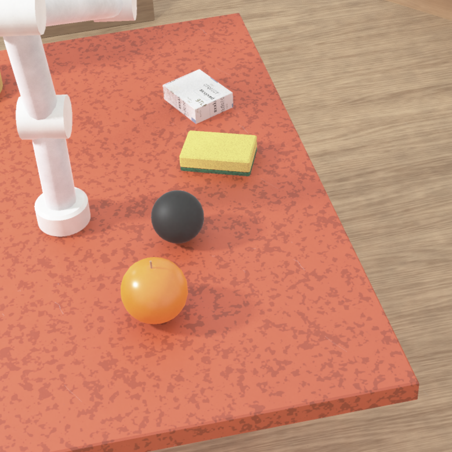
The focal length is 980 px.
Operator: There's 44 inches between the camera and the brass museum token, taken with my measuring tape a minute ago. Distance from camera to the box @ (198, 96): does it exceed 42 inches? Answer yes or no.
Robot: Yes
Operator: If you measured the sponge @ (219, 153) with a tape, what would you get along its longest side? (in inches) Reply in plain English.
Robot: Roughly 4 inches.
